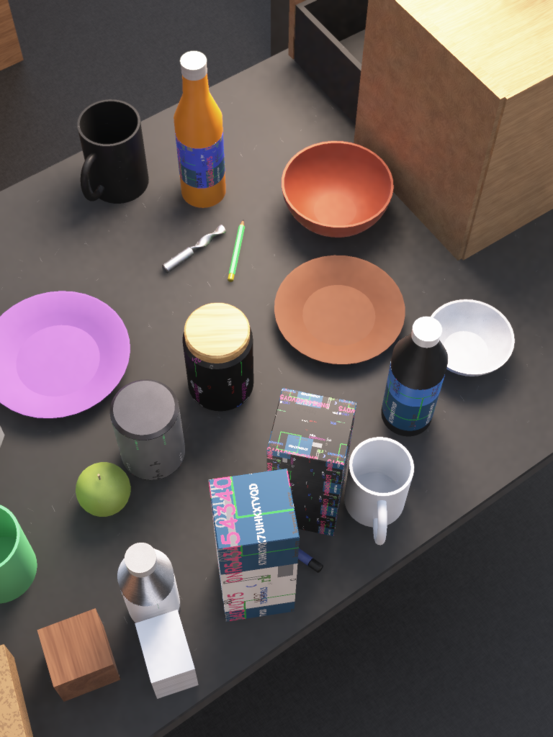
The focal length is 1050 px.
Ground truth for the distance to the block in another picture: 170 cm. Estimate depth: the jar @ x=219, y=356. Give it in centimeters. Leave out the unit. 114.2
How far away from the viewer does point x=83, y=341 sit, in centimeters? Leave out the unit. 129
